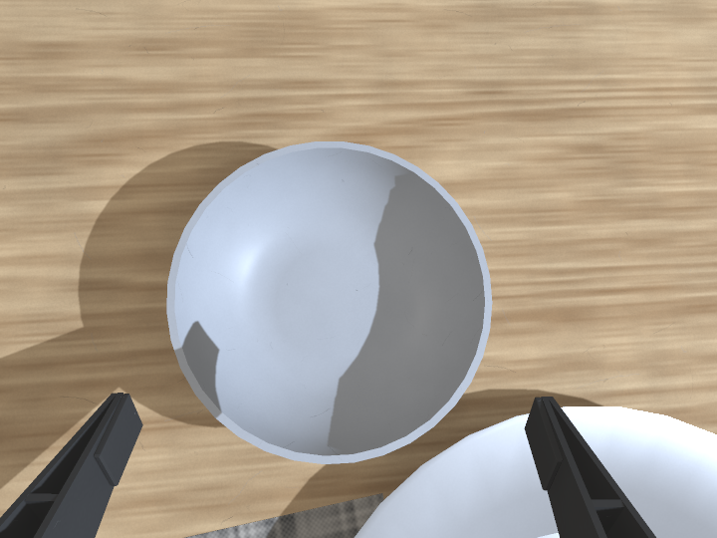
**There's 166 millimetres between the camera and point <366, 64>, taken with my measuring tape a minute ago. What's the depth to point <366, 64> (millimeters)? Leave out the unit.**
166

